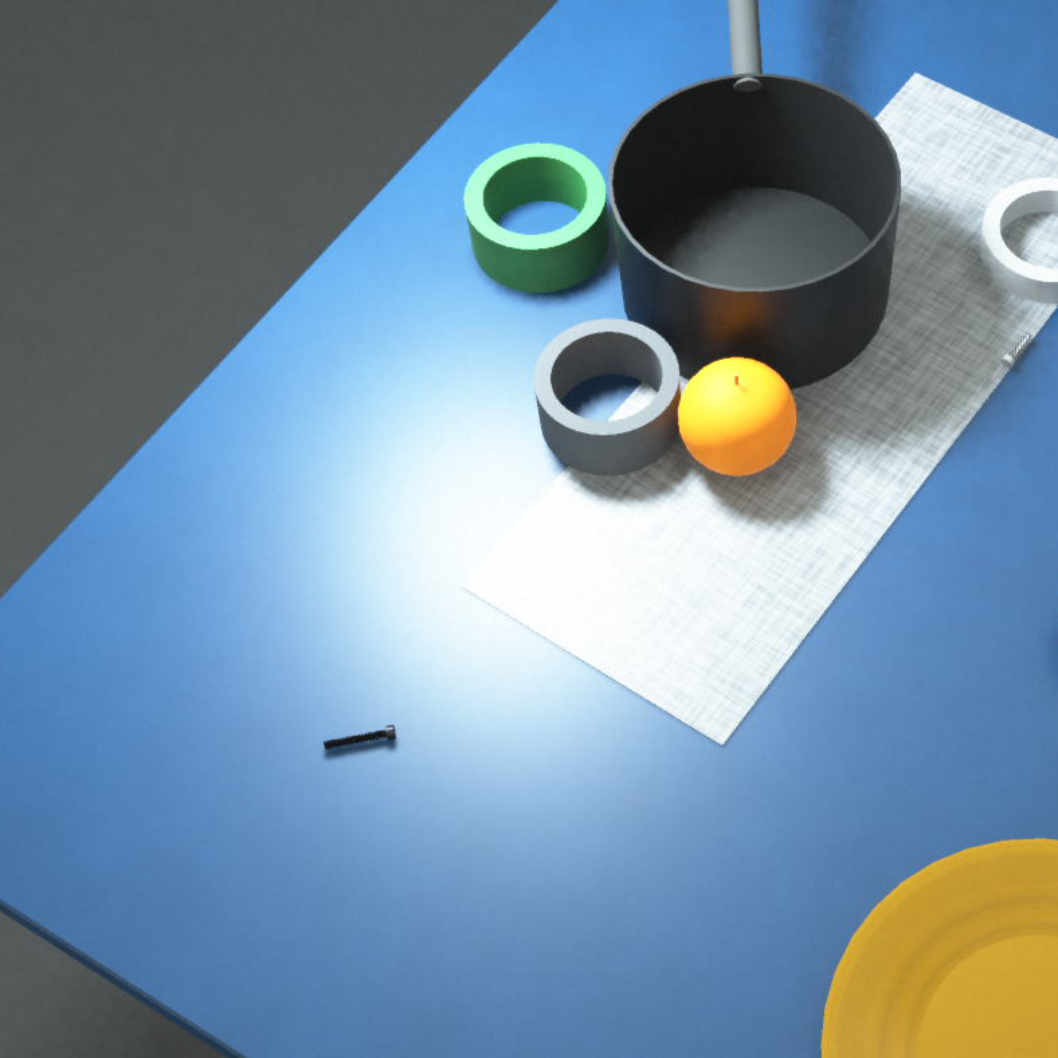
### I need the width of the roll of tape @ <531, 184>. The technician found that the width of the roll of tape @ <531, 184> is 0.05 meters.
0.05 meters.

